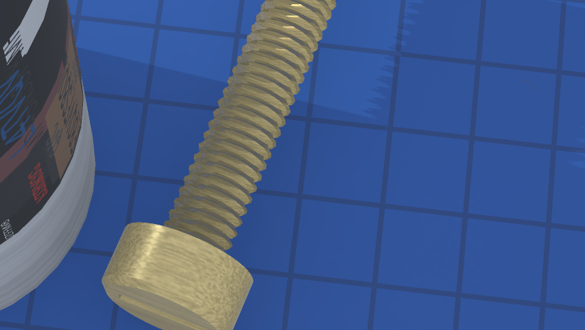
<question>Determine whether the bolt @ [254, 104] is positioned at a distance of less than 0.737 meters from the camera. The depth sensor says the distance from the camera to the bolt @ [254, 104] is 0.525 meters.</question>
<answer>yes</answer>
